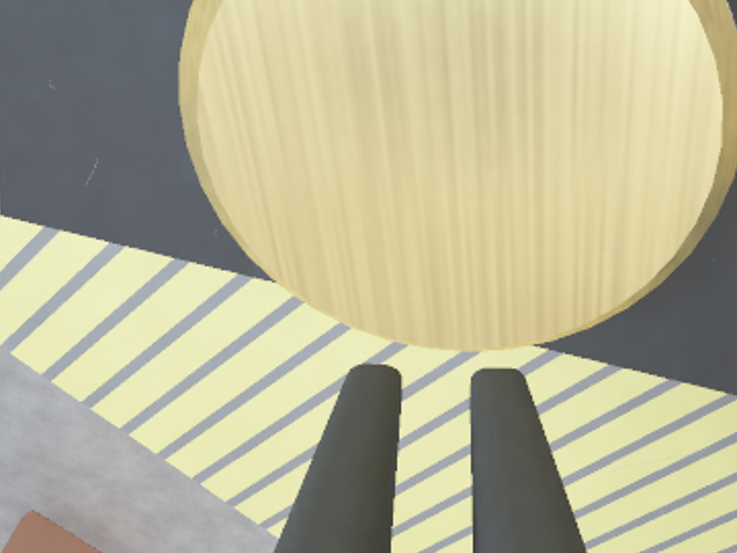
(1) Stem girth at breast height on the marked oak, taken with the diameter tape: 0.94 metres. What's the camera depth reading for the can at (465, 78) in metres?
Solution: Roughly 0.12 metres
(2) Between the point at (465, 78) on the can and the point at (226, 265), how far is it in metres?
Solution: Roughly 0.09 metres
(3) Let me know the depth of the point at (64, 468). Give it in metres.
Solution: Roughly 1.52 metres
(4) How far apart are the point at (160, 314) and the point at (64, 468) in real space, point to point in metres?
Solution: Roughly 1.38 metres
